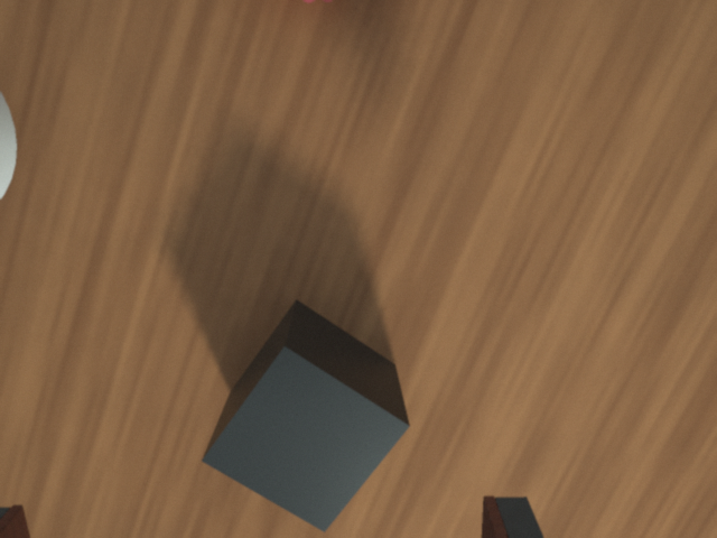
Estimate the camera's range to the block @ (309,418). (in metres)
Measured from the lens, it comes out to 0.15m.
0.15m
